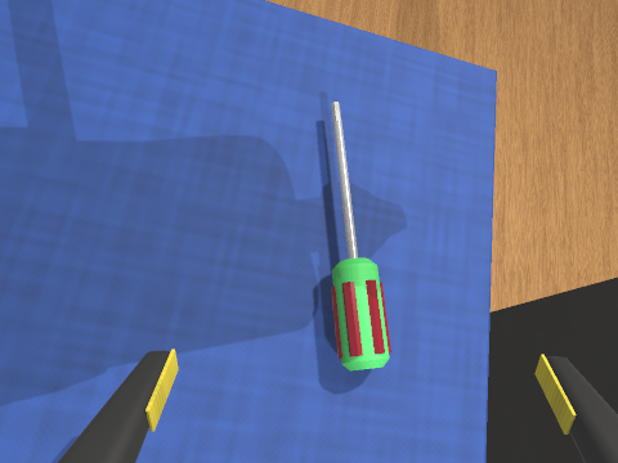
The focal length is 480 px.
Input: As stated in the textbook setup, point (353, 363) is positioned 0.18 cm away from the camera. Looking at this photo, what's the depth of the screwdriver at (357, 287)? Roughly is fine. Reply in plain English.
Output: 0.19 m, roughly.
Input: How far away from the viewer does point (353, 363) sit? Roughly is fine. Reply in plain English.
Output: About 0.18 m, going by the photo. Is 0.18 cm a typo?
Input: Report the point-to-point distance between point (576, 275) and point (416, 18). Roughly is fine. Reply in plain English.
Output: About 0.78 m apart.
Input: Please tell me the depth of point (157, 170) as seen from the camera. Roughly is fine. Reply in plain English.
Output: The depth is 0.21 m.
